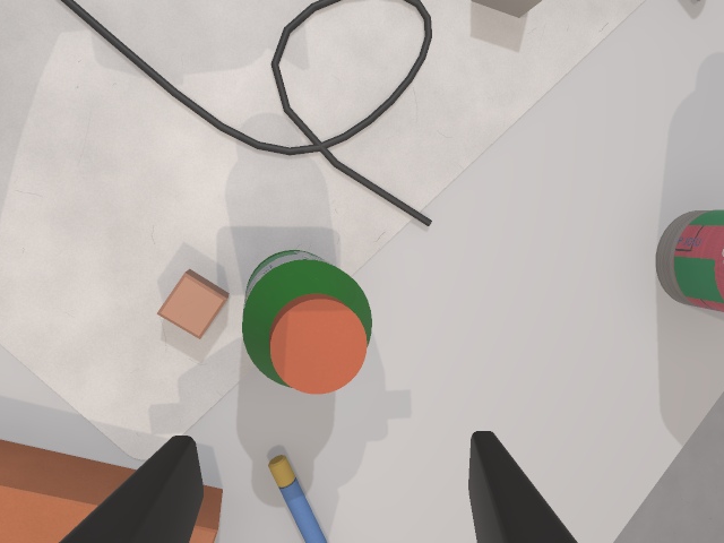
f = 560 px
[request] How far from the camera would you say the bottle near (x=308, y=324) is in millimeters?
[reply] 172 mm
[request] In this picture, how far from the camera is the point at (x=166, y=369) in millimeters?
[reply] 278 mm
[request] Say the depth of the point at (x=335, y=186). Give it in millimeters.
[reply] 285 mm
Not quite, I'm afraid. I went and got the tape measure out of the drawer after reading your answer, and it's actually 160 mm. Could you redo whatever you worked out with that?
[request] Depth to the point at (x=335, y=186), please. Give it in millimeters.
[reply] 160 mm
